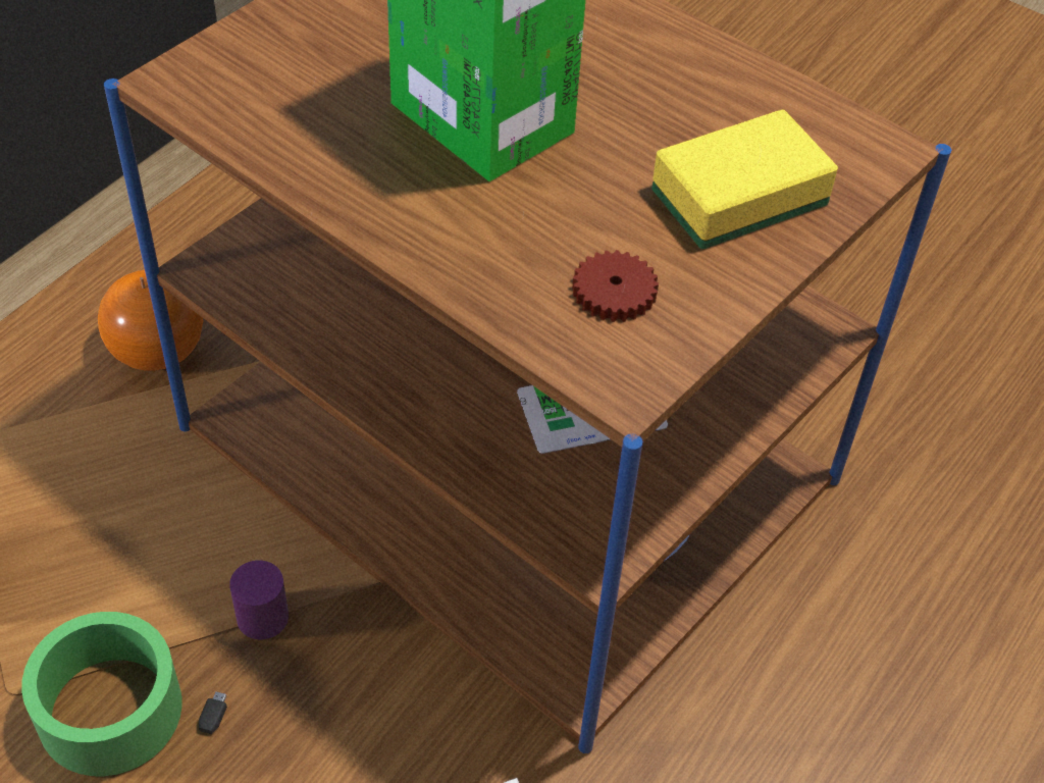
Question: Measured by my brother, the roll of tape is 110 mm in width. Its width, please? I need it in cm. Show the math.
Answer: Physical span = 11.0 cm (given)
Answer: 11.0 cm
